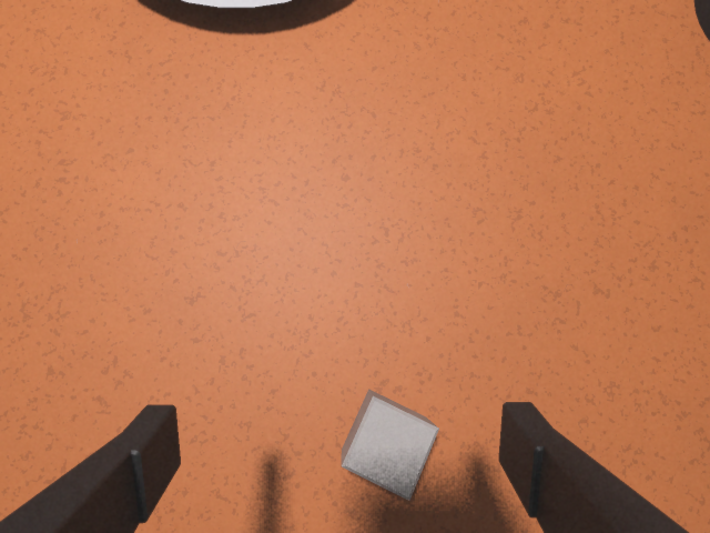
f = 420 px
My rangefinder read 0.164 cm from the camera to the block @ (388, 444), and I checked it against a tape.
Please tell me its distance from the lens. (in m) I think there's been a mix-up: it looks like 0.164 metres, not 0.164 cm.
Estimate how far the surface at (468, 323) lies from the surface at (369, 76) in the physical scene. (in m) 0.142 metres
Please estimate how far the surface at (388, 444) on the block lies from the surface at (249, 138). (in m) 0.163 metres
